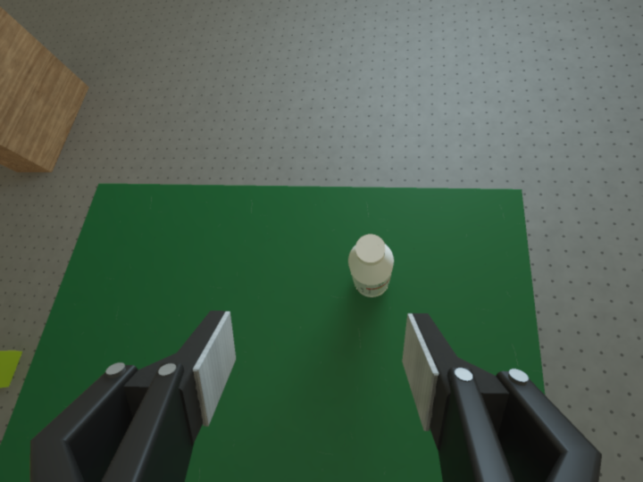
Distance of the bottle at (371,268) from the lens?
Roughly 32.2 centimetres
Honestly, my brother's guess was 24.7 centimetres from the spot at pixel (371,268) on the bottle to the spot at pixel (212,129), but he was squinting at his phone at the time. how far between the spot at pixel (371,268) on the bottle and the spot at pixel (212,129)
Roughly 155.9 centimetres
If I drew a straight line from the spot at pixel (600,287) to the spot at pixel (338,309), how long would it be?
Roughly 115.2 centimetres
